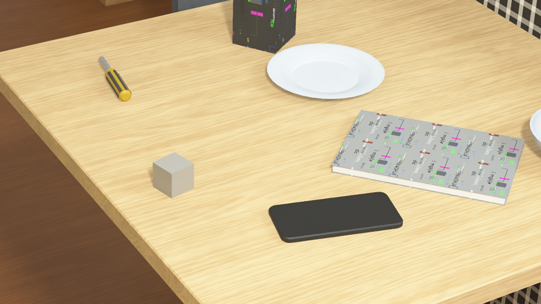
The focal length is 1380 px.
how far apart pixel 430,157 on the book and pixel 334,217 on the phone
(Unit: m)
approximately 0.19 metres
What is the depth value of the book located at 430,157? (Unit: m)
approximately 1.77 metres
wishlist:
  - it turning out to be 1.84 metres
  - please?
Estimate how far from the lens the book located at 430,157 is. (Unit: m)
approximately 1.77 metres
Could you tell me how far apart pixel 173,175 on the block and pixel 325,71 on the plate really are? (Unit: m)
approximately 0.39 metres
